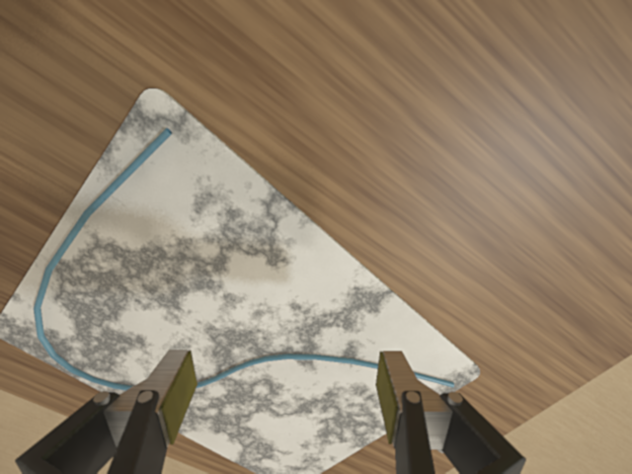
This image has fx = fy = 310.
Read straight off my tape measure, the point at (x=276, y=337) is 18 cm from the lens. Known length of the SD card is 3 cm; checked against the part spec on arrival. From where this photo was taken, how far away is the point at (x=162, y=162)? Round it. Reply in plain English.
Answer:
That's 14 cm.
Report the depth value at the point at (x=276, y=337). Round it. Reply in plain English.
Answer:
It's 18 cm, as stated.
